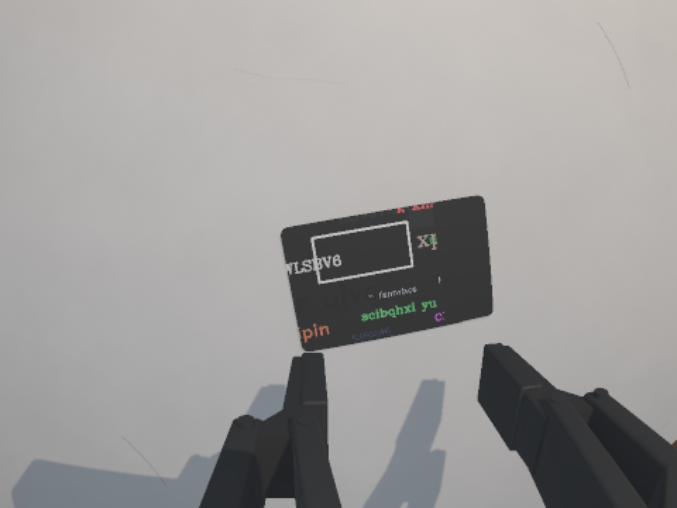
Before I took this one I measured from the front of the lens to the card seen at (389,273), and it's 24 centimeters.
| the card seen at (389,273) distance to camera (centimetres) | 24 |
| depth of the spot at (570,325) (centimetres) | 25.9 |
